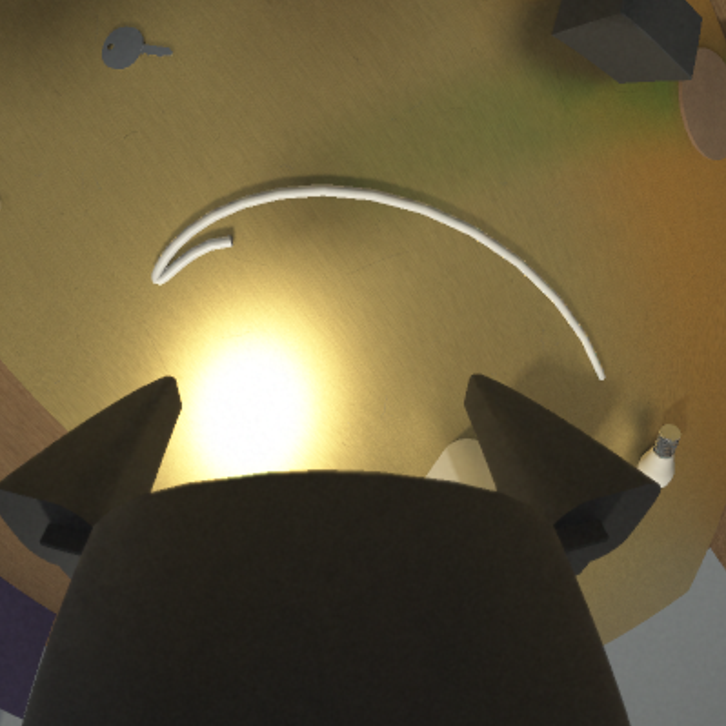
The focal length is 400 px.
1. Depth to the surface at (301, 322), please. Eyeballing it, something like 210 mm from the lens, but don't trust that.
238 mm.
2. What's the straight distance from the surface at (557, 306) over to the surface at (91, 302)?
308 mm.
